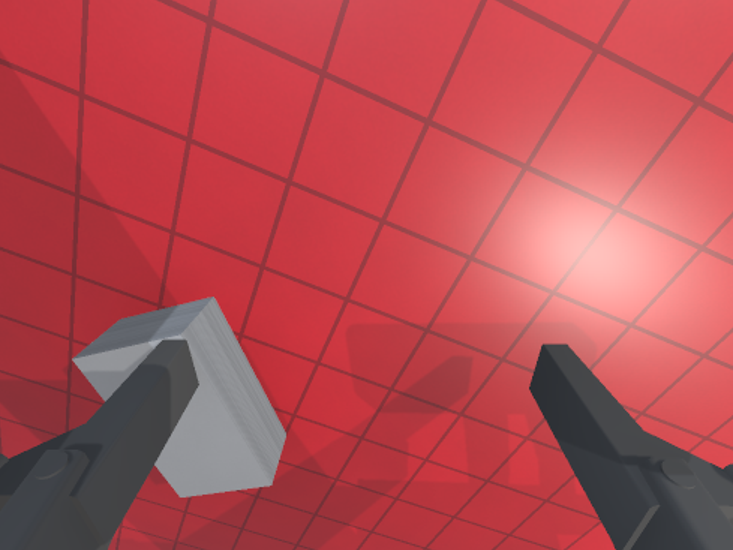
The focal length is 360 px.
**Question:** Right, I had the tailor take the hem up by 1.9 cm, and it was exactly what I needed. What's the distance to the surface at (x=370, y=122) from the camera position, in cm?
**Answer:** 8.7 cm.

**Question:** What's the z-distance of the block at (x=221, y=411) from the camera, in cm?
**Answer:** 10.4 cm.

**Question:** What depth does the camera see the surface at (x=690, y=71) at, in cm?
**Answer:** 8 cm.

